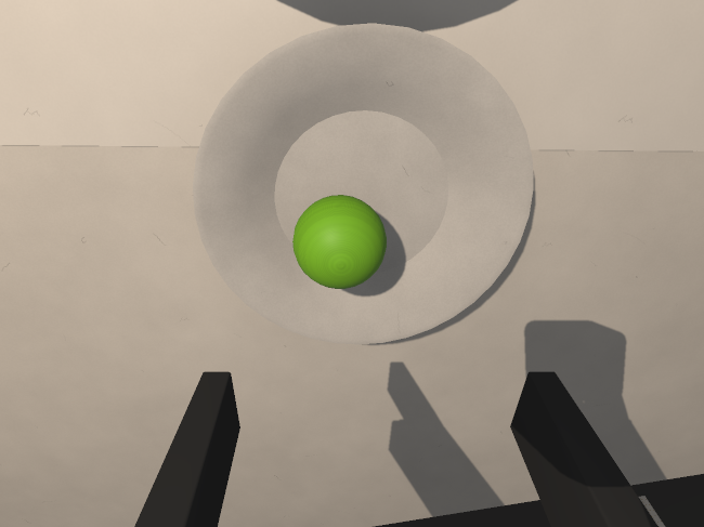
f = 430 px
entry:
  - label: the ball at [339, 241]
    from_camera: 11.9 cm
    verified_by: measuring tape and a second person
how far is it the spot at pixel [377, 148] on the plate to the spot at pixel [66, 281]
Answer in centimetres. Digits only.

12.4

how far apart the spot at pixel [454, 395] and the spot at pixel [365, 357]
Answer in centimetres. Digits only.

4.8

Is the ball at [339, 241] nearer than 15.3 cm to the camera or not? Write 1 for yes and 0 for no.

1

